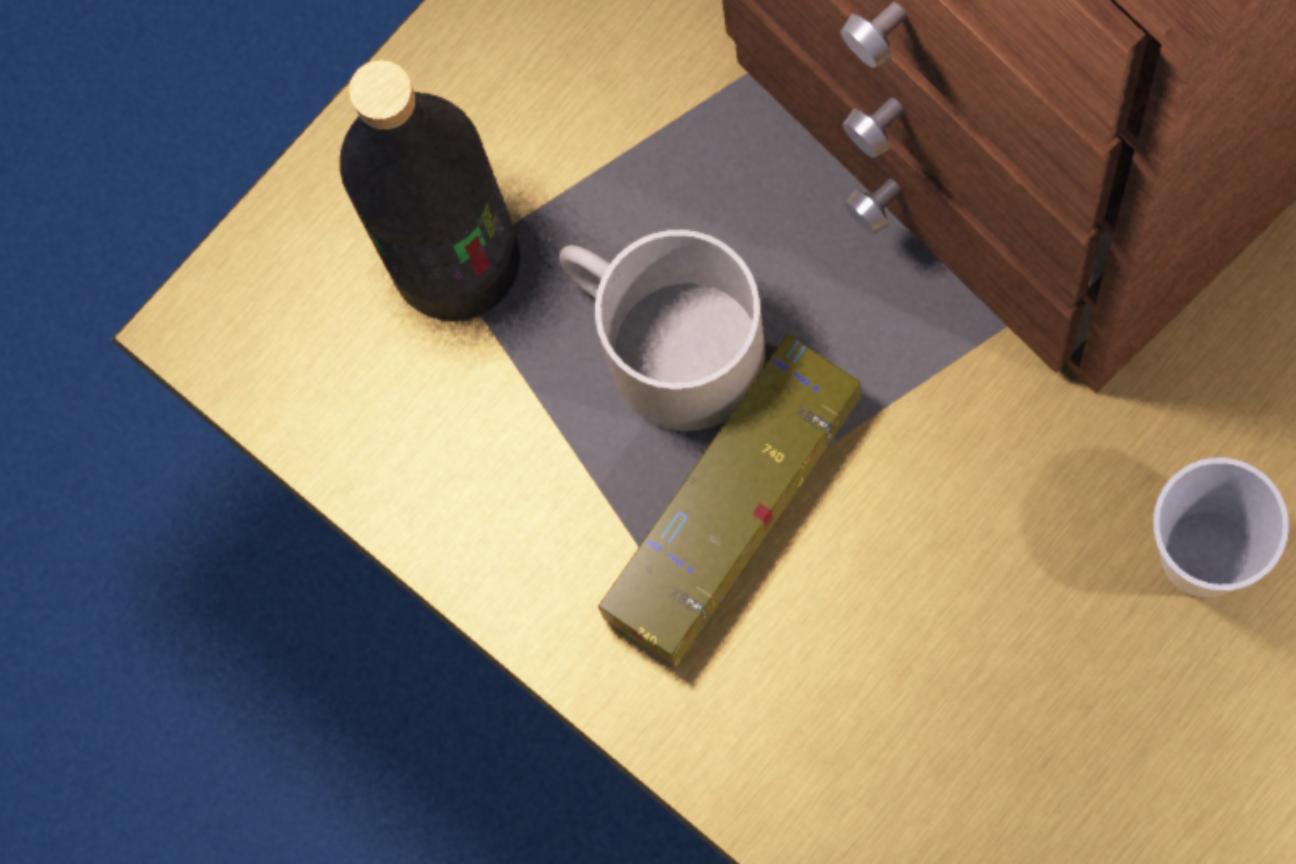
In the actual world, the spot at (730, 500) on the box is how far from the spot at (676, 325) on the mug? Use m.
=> 0.12
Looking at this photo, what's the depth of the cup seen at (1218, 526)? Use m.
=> 1.88
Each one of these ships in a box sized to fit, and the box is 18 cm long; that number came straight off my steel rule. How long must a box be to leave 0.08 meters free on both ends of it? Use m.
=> 0.34
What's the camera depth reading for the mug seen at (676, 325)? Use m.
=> 1.81
